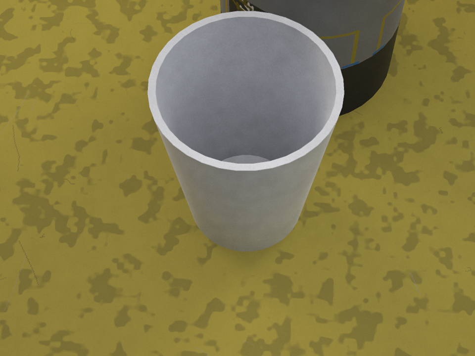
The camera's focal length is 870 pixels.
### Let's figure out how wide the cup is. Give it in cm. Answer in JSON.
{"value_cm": 7.2}

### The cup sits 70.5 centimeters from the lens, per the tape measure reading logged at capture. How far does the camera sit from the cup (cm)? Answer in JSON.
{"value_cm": 70.5}

